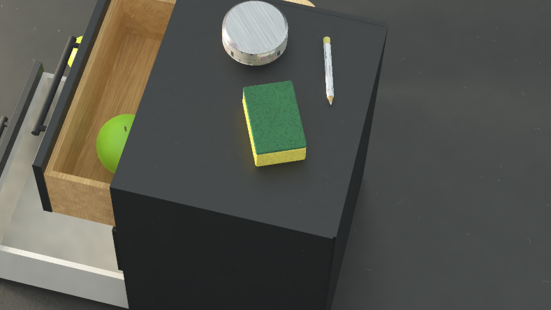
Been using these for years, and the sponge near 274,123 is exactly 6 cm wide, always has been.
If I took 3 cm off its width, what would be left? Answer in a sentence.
That comes to 3 cm.
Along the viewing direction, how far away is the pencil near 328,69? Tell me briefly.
160 cm.
